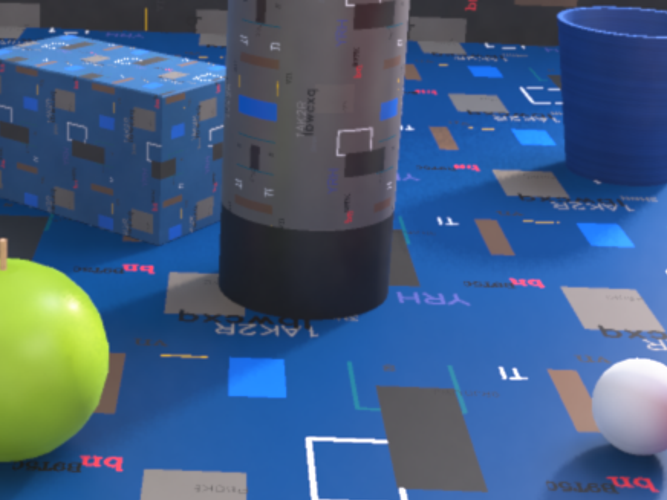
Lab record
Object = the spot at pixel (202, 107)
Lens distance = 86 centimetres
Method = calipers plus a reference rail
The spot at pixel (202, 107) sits 86 centimetres from the camera.
